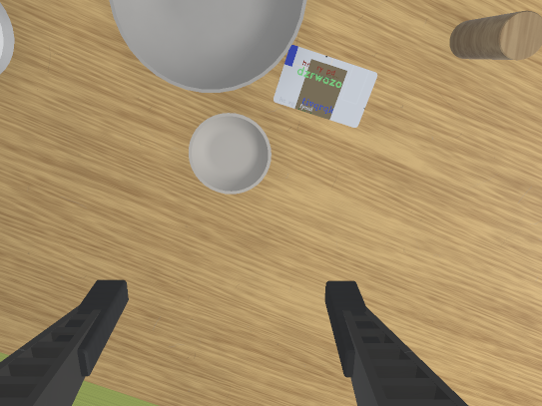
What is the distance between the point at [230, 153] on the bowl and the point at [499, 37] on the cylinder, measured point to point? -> Approximately 241 mm.
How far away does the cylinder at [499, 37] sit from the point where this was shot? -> Approximately 302 mm.
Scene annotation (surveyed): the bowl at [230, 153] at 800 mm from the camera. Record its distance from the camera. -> The answer is 800 mm.
